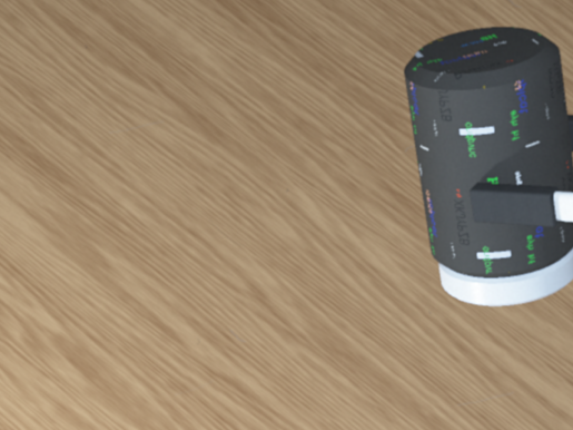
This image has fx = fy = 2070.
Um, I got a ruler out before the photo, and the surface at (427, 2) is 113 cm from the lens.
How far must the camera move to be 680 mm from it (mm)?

That comes to 450 mm.

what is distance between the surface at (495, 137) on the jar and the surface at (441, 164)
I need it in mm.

Straight line: 27 mm.

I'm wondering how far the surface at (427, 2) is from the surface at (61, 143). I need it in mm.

I get 213 mm.

